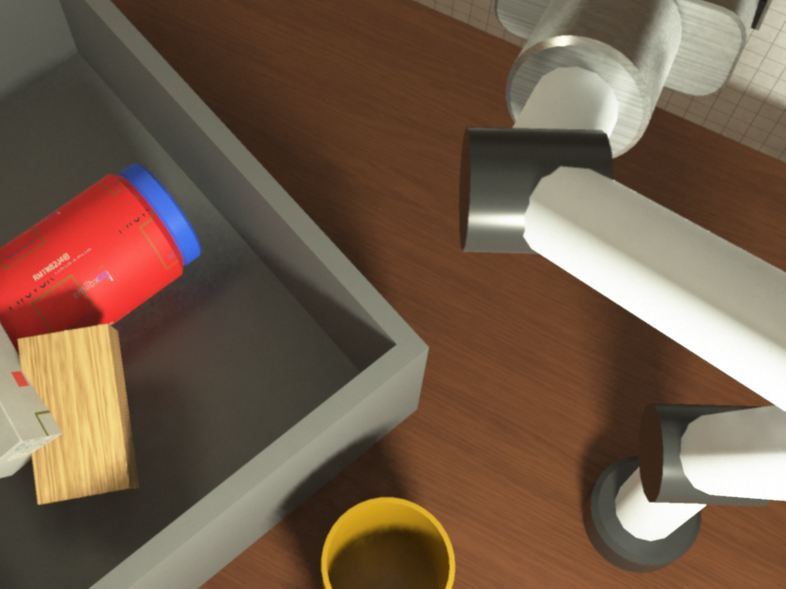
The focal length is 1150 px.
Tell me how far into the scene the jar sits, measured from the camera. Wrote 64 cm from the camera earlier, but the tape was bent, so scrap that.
about 73.4 cm
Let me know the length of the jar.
about 13.4 cm
